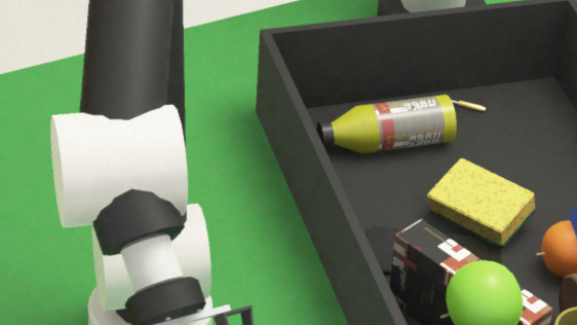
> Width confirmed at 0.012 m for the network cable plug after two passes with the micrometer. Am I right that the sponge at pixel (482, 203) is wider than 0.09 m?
no
